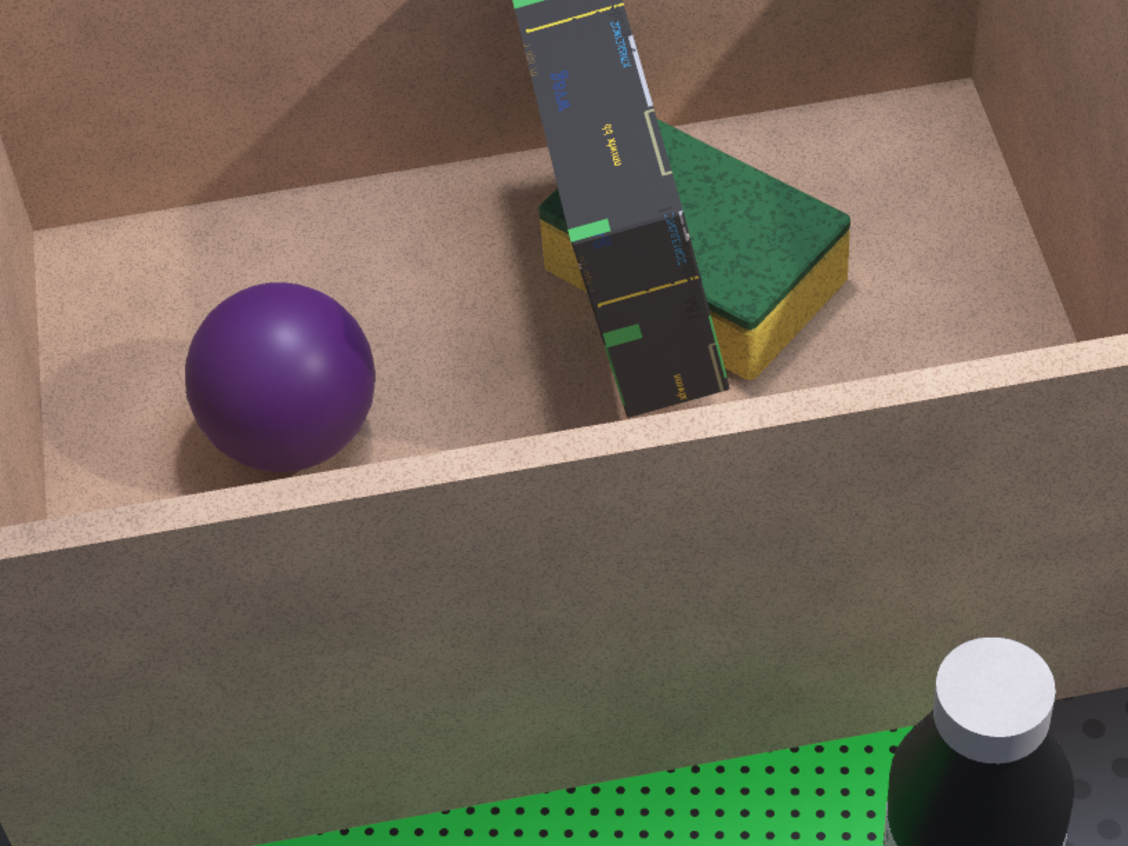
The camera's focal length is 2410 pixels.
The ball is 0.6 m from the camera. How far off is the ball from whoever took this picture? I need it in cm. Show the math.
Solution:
Distance from the camera = 60.0 cm (as stated)
There's nothing to calculate: the depth is 60.0 cm.
